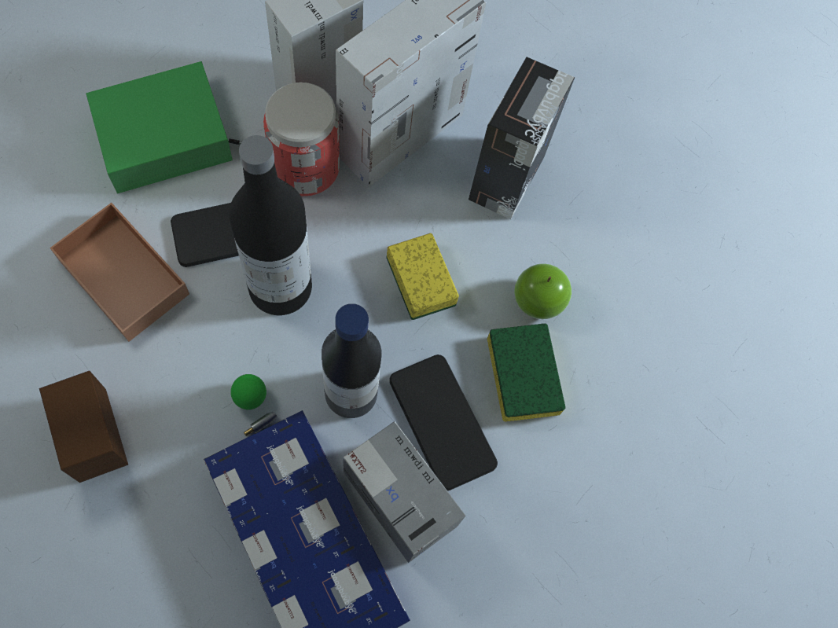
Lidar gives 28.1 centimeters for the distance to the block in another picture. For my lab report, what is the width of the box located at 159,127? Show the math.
Distance from the camera ~ 108.7 cm
Endpoints: (99, 143), (217, 110)
Apparent size = sqrt((217 - 99)**2 + (143 - 110)**2) = 123 px
Focal length ~ 890 px
Actual size = distance from the camera * apparent size / focal length = 108.7 * 123 / 890 = 15.0 cm
